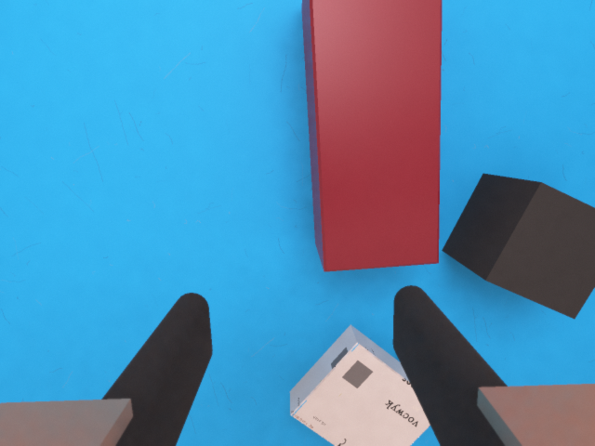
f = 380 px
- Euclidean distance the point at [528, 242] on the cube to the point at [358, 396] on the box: 13.8 cm.
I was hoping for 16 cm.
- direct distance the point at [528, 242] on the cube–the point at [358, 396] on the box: 13.8 cm.
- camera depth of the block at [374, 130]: 17.7 cm.
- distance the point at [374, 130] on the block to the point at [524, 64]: 12.6 cm.
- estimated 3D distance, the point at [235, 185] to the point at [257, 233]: 3.4 cm.
